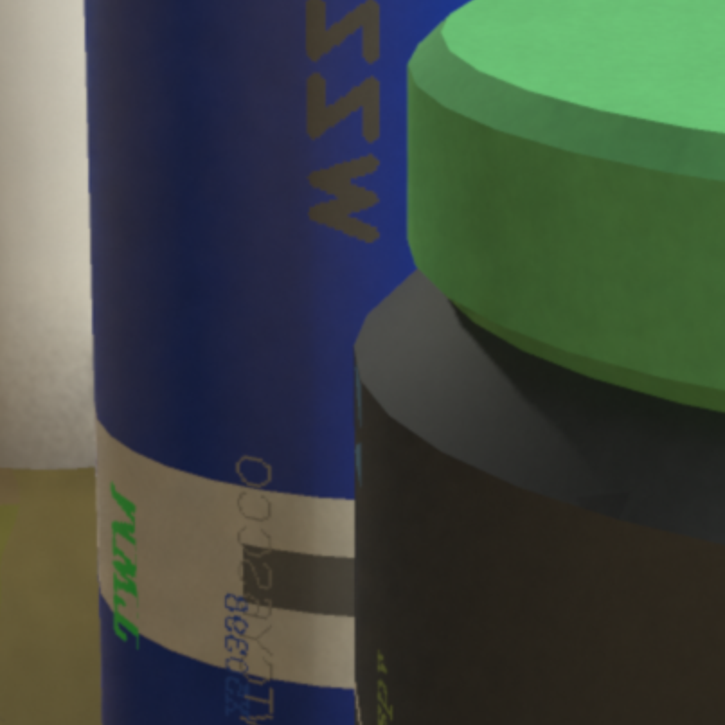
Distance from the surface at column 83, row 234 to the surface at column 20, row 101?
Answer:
About 0.023 m
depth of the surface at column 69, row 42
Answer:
About 0.433 m
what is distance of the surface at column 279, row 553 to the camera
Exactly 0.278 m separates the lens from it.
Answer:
0.278 m
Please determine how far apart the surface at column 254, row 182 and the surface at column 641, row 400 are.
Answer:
About 0.119 m
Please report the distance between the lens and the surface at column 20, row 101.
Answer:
About 0.436 m
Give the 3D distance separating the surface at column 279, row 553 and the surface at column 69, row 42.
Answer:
About 0.173 m
